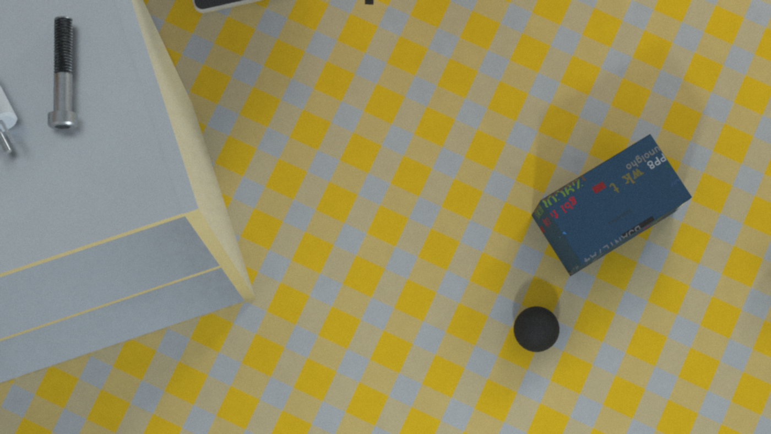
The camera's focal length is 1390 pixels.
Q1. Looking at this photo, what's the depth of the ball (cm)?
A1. 128 cm

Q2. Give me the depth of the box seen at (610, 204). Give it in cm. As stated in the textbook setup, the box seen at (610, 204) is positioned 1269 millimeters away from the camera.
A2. 126.9 cm

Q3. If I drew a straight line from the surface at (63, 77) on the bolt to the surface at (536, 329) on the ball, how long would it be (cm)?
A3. 56.1 cm

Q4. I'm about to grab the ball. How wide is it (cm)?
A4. 4.2 cm

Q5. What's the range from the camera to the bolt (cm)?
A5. 88.1 cm

